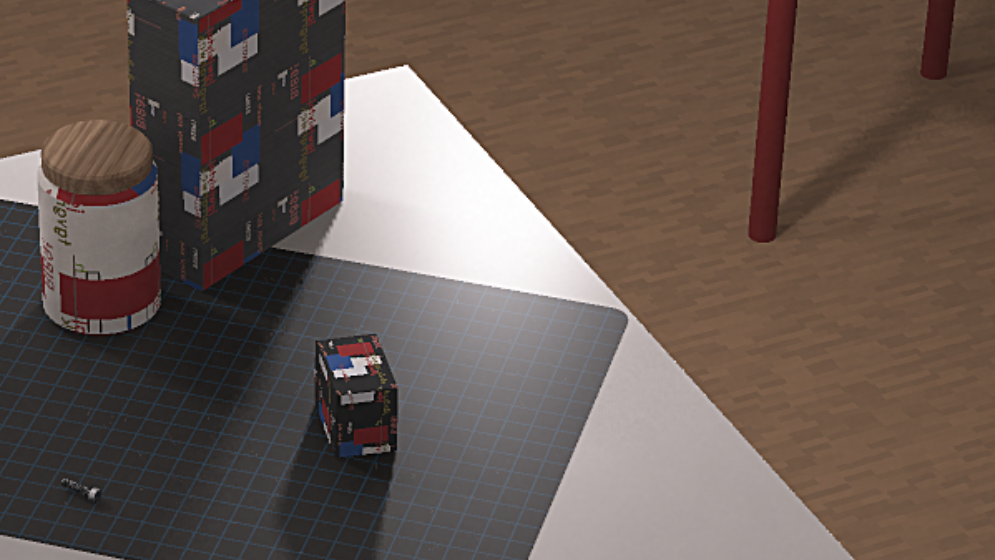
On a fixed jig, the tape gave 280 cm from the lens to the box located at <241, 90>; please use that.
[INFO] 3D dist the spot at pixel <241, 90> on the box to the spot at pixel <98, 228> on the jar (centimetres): 16
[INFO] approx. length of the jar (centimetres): 16
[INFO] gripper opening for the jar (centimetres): 9
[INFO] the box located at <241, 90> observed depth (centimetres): 280
